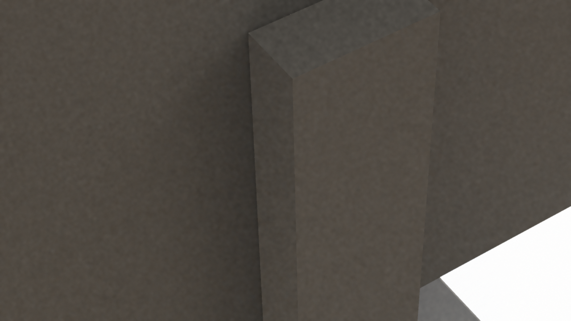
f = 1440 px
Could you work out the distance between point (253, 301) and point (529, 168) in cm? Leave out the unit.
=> 13.4
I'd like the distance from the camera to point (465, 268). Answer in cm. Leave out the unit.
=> 73.8
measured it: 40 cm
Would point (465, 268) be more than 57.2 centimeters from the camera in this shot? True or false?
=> false
